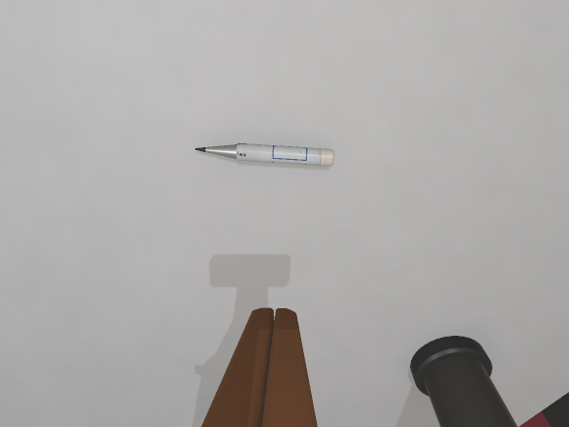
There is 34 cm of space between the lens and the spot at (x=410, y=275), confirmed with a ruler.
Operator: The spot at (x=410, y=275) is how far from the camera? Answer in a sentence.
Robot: It's 34 cm.
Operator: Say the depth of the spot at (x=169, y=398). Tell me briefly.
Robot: 43.4 cm.
